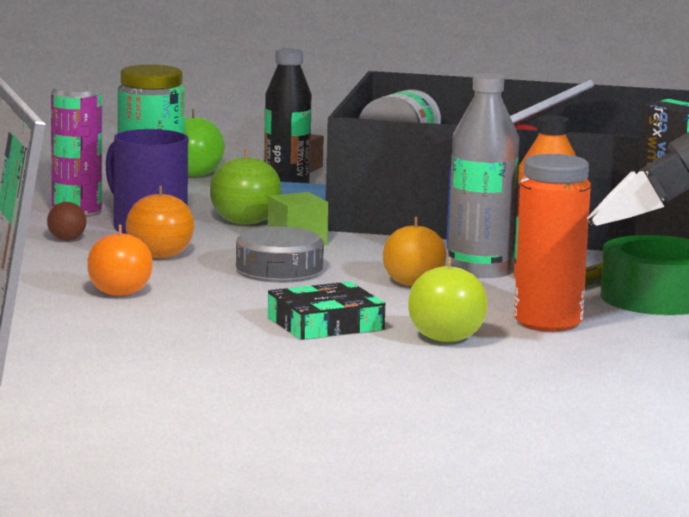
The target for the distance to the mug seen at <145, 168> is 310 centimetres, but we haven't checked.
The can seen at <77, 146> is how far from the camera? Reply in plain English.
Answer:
The distance between the lens and the can seen at <77, 146> is 249 centimetres.
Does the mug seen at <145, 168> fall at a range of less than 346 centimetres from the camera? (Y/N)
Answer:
Y
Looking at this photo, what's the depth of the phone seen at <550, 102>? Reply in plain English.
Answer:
The camera is separated from the phone seen at <550, 102> by 255 centimetres.
